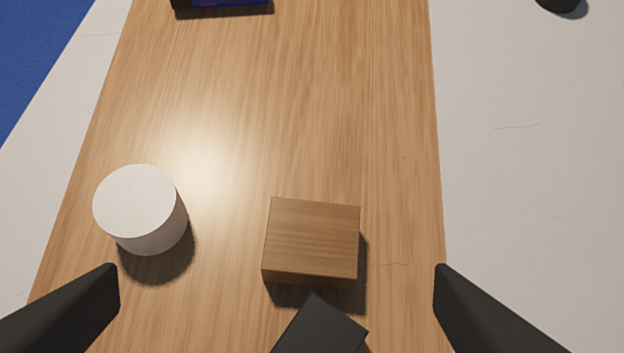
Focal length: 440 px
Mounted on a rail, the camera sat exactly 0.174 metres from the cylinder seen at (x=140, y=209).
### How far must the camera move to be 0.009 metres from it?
0.165 metres

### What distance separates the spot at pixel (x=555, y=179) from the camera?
approx. 0.219 metres

